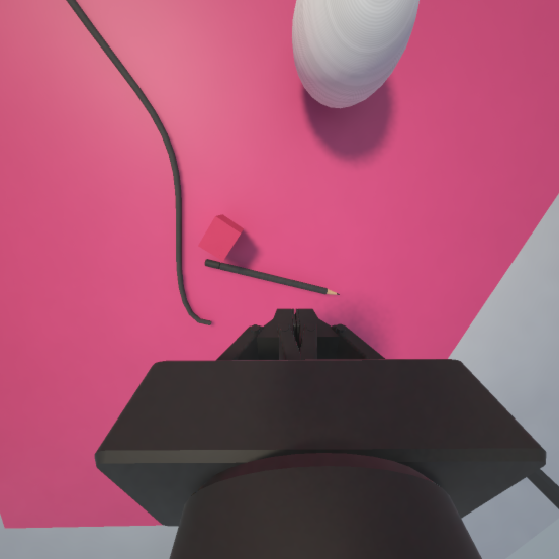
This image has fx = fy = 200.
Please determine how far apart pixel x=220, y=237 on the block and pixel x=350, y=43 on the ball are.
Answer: 13 cm
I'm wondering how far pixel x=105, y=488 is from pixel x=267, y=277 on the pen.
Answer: 39 cm
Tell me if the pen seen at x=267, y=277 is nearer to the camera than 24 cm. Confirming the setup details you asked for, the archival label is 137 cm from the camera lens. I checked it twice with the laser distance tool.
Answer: yes
